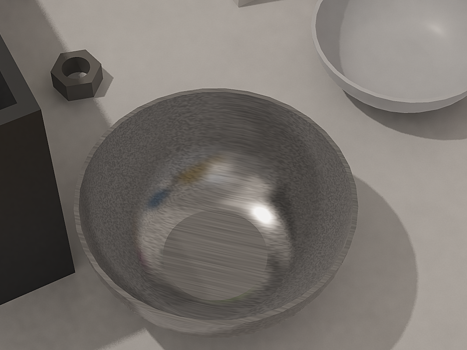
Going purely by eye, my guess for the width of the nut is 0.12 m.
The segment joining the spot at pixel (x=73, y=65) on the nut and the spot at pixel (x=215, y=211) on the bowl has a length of 0.163 m.
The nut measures 0.037 m across.
